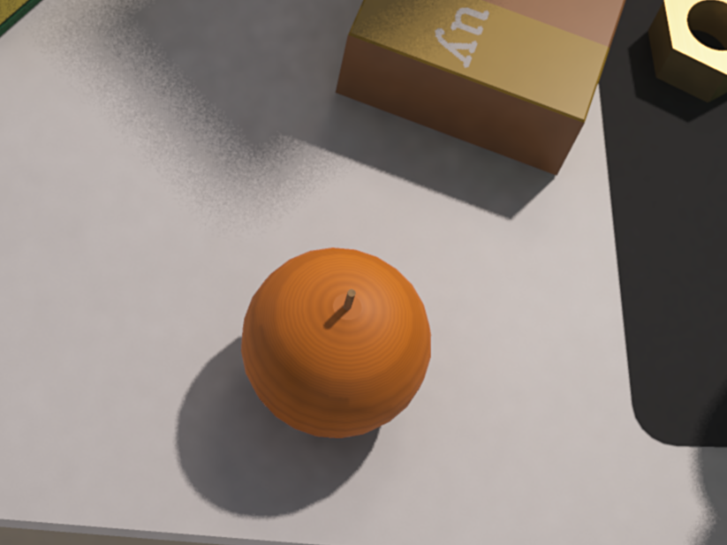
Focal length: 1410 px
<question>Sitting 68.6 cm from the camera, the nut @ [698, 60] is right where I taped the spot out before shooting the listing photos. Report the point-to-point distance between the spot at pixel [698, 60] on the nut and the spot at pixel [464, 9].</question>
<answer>Straight line: 12.3 cm.</answer>
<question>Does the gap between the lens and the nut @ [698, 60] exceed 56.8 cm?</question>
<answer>yes</answer>
